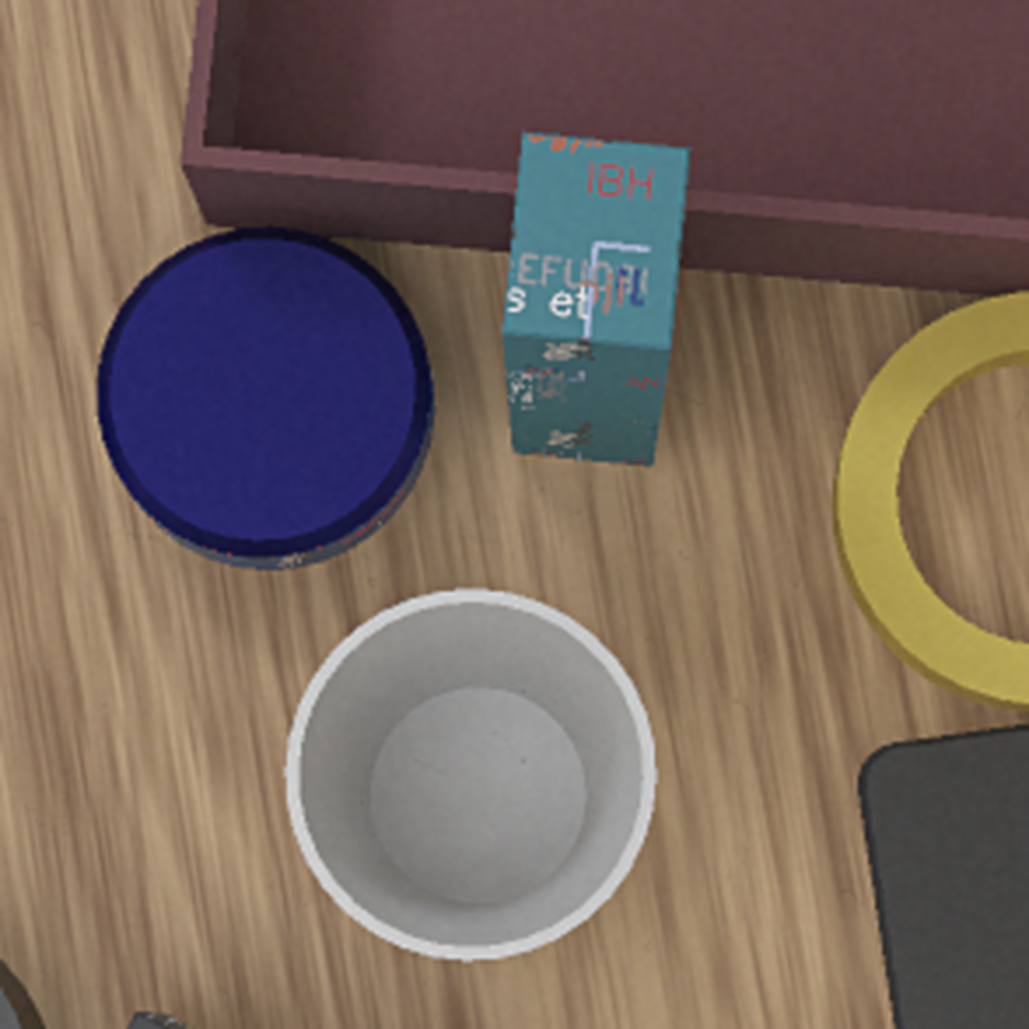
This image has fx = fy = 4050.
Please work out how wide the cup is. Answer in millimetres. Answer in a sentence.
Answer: It measures about 86 mm.
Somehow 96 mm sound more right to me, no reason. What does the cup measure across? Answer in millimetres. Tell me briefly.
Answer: The cup: about 86 mm.
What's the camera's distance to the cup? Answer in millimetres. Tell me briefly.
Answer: Somewhere near 1035 mm.
